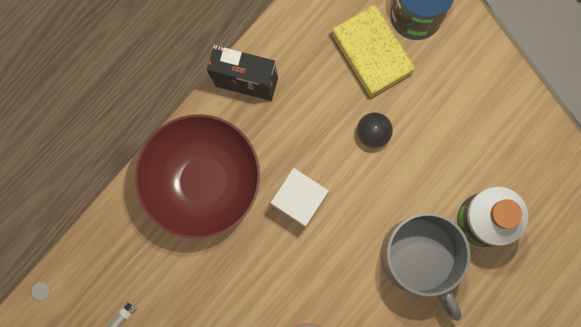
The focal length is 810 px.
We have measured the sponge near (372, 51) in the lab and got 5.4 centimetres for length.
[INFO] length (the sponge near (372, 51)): 5.4 centimetres.
